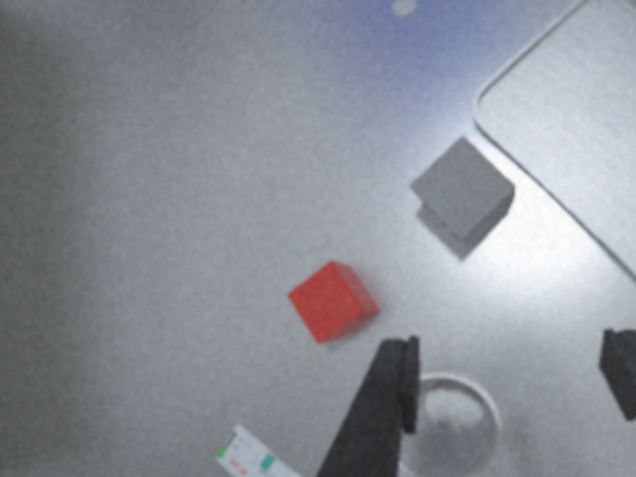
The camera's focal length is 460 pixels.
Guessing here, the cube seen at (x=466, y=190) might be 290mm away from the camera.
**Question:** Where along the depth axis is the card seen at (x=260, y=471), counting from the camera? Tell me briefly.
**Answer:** 408mm or so.

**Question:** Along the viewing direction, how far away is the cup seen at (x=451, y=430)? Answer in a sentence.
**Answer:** That's 342mm.

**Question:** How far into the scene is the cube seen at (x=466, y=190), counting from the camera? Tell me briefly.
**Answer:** Roughly 313mm.

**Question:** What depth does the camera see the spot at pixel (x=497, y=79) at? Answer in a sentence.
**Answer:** I'd estimate 359mm.

